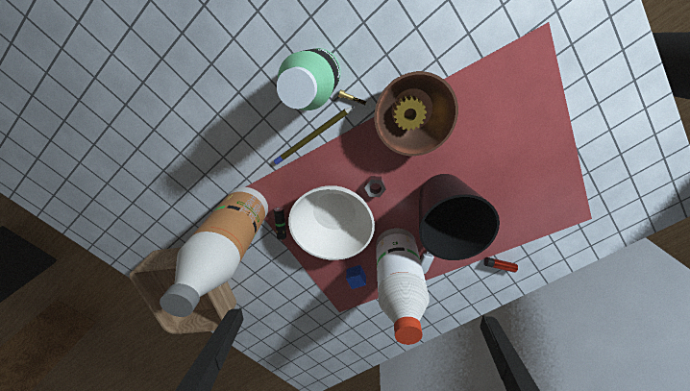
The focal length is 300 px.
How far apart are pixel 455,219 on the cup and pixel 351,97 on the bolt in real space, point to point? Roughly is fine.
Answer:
21 centimetres
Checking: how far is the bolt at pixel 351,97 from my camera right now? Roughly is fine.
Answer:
37 centimetres
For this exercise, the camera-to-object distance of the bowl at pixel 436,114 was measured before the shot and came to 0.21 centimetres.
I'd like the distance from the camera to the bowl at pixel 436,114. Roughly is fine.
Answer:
That 0.21 centimetres doesn't fit this picture. I'd estimate 37 centimetres.
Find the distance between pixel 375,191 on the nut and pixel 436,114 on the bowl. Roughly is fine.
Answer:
13 centimetres
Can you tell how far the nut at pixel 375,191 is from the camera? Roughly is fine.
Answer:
42 centimetres
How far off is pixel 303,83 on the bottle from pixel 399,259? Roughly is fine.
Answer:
25 centimetres
